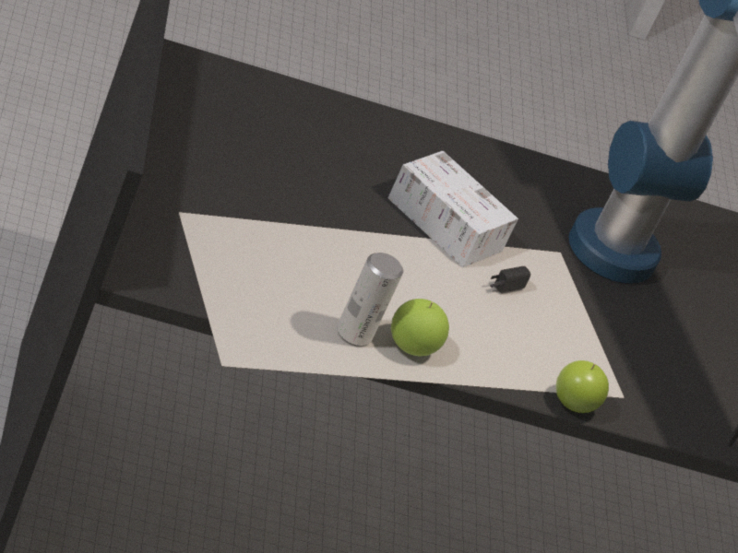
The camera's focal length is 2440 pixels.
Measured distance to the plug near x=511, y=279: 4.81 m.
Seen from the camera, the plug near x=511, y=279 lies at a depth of 4.81 m.
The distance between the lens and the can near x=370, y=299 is 4.48 m.
